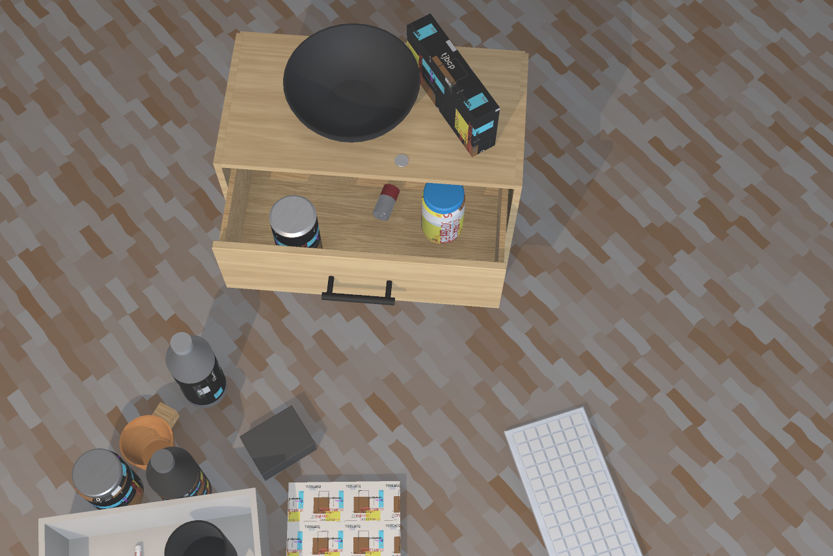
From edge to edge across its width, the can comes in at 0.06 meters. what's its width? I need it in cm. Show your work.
Actual size: about 6.0 cm (as stated)
Answer: 6.0 cm
